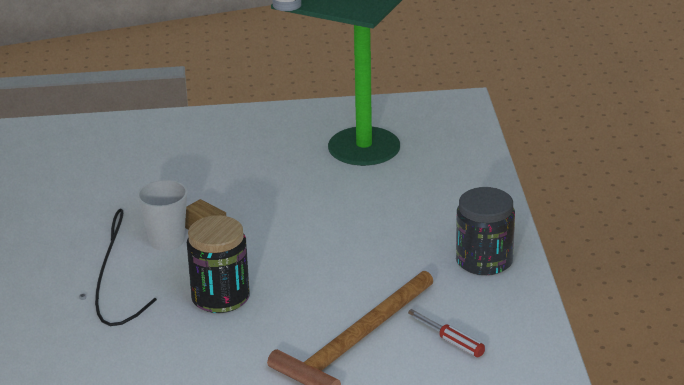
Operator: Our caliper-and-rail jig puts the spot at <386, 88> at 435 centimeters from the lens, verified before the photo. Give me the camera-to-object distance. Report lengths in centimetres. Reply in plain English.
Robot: The camera is separated from the spot at <386, 88> by 435 centimeters.
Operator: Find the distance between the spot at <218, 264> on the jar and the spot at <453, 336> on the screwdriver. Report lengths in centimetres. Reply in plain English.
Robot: The vector from the spot at <218, 264> on the jar to the spot at <453, 336> on the screwdriver has a length of 35 centimeters.
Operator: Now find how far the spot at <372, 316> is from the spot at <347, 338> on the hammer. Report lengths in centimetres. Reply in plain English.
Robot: As the crow flies, the spot at <347, 338> on the hammer to the spot at <372, 316> is 6 centimeters.
